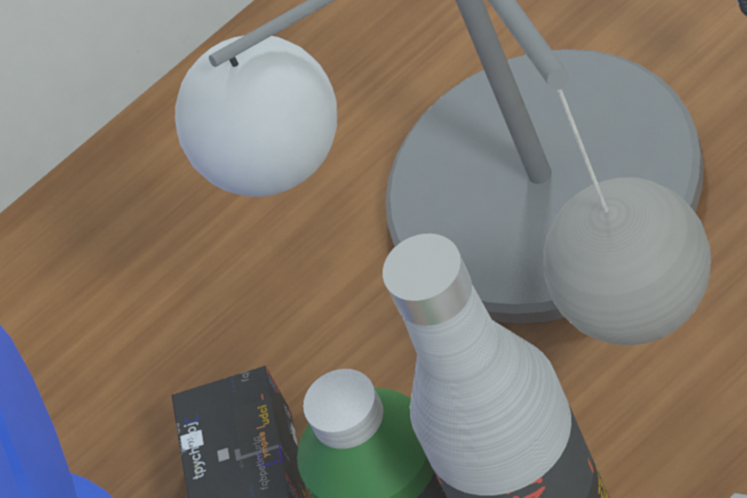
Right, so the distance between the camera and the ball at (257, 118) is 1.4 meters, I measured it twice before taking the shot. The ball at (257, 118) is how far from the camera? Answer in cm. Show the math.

Distance ~ 140.0 cm, as given
No estimate is needed, so the answer is 140.0 cm.
